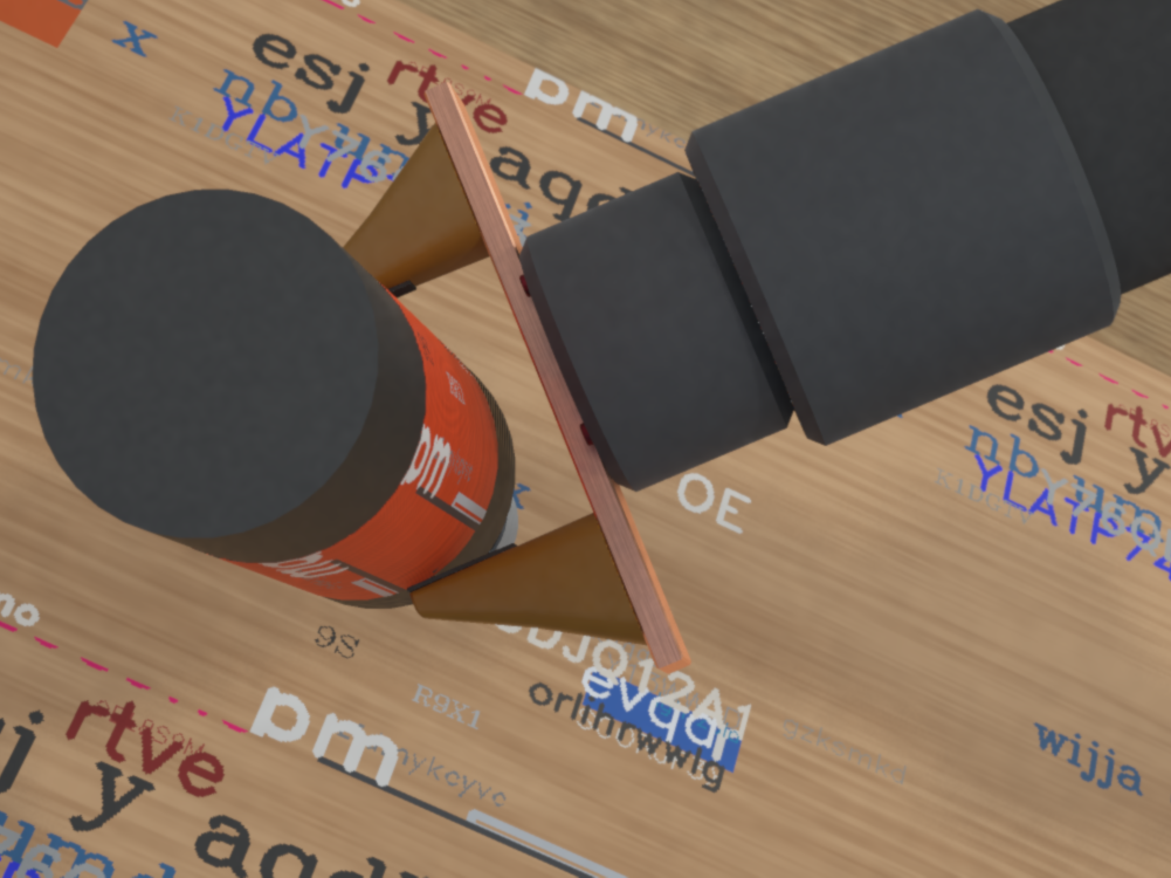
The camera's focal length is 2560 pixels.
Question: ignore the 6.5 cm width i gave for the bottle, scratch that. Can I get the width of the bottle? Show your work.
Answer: Distance from the camera ~ 43.9 cm
Edge pixels: (164, 536), (392, 295)
Apparent size = sqrt((392 - 164)**2 + (536 - 295)**2) = 332 px
True size = distance from the camera * apparent size / focal length = 43.9 * 332 / 2560 = 5.7 cm
